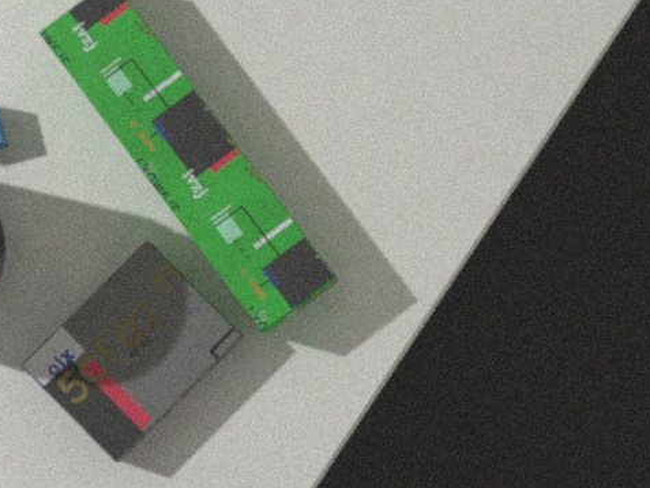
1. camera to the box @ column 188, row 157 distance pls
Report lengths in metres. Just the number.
1.27
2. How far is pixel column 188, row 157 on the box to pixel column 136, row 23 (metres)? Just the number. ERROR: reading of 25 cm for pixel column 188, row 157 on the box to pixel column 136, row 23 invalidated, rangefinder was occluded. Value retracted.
0.07
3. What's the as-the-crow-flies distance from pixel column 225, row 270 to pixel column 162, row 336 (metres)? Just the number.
0.05
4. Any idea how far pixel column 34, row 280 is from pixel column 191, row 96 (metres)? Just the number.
0.13
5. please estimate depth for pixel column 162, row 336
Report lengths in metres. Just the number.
1.28
